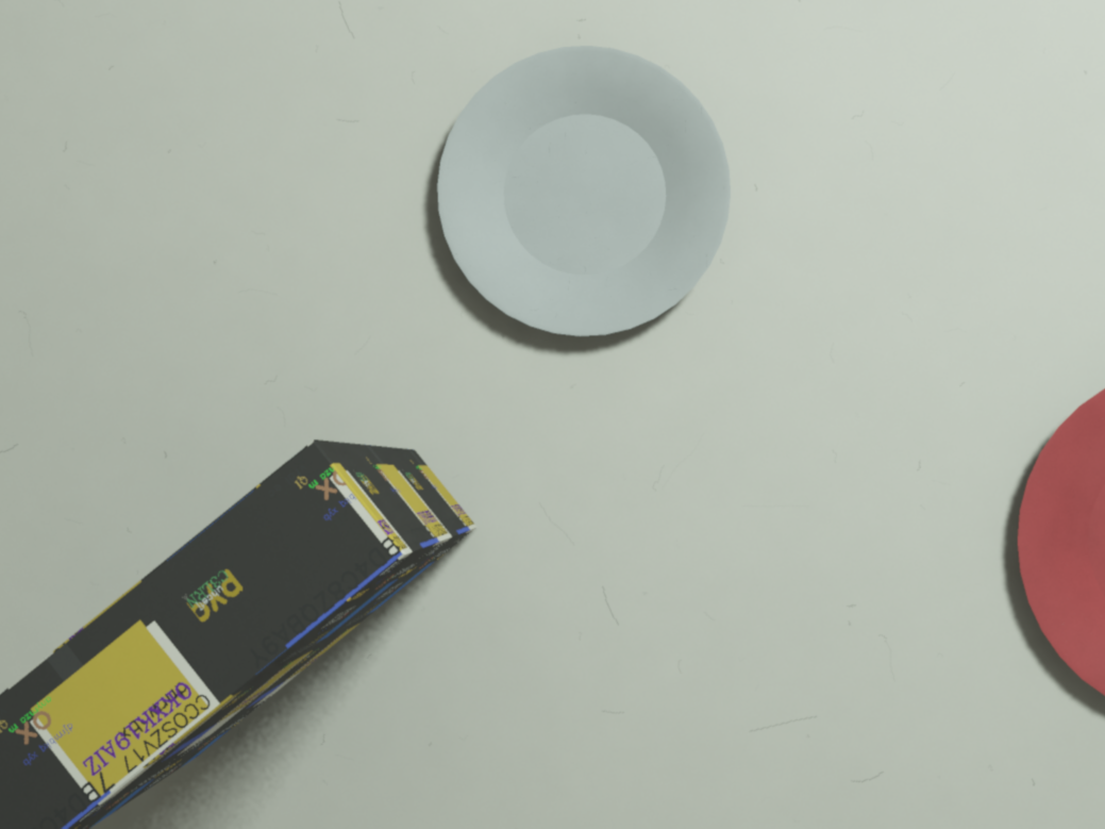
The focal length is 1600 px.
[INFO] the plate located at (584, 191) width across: 16 cm
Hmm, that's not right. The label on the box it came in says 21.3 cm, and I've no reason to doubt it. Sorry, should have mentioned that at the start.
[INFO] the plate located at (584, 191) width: 21.3 cm
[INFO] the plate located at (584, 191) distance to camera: 119.3 cm
